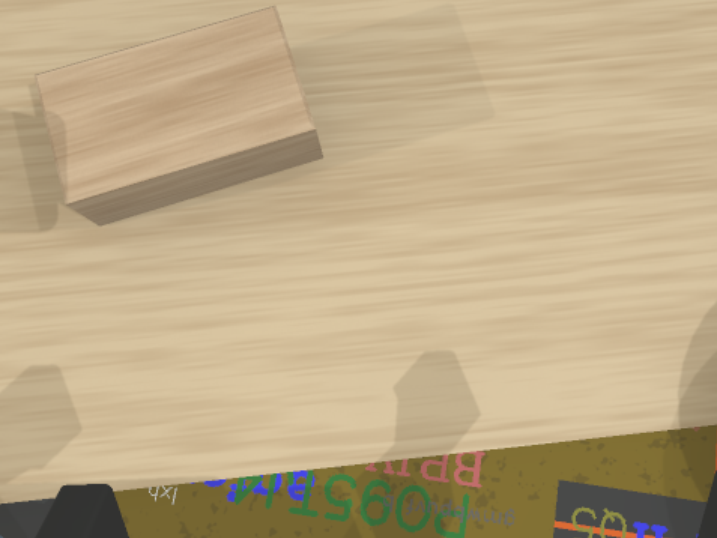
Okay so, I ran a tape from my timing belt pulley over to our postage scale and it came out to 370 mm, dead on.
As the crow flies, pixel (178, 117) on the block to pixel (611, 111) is 139 mm.
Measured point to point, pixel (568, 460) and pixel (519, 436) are 17 mm apart.
